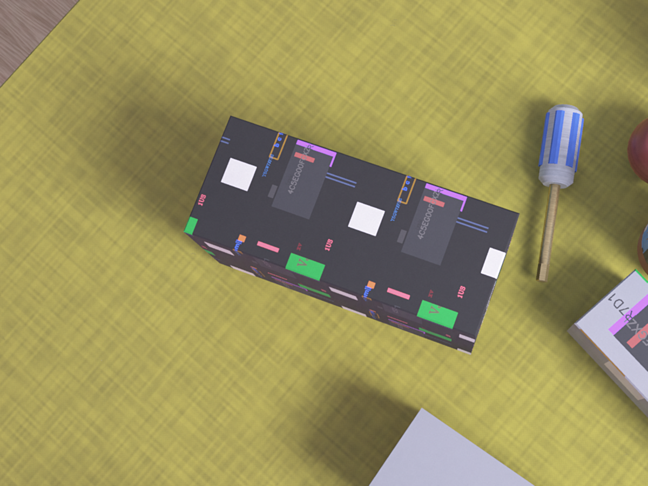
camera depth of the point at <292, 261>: 54.4 cm
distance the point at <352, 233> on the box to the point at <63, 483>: 23.9 cm
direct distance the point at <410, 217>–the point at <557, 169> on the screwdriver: 11.9 cm
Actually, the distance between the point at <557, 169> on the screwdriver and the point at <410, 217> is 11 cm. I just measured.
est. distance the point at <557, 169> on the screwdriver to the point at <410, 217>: 11 cm
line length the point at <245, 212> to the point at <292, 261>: 3.4 cm
